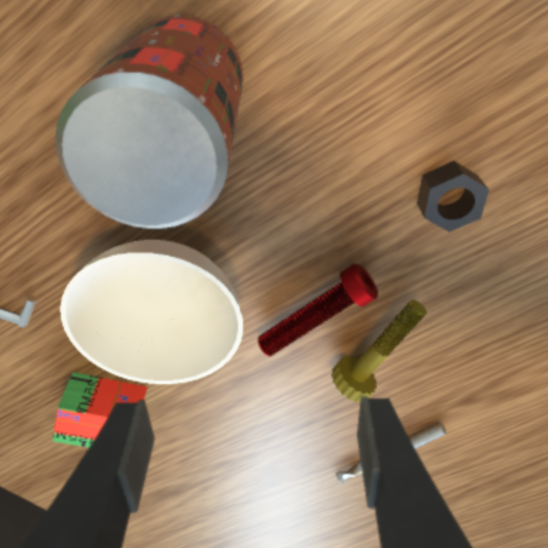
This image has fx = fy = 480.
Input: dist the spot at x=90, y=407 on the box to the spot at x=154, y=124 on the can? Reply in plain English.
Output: Straight-line distance, the spot at x=90, y=407 on the box to the spot at x=154, y=124 on the can: 31.8 cm.
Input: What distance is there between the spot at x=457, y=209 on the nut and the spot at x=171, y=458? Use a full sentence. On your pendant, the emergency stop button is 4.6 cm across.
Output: Measured in 3D, the distance from the spot at x=457, y=209 on the nut to the spot at x=171, y=458 is 38.7 cm.
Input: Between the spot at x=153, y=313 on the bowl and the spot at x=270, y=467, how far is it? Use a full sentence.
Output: The vector from the spot at x=153, y=313 on the bowl to the spot at x=270, y=467 has a length of 24.6 cm.
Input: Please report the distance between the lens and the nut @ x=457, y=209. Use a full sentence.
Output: The camera sees the nut @ x=457, y=209 at a depth of 32.6 cm.
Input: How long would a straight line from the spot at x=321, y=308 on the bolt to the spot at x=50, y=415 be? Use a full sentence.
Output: Measured in 3D, the distance from the spot at x=321, y=308 on the bolt to the spot at x=50, y=415 is 29.4 cm.
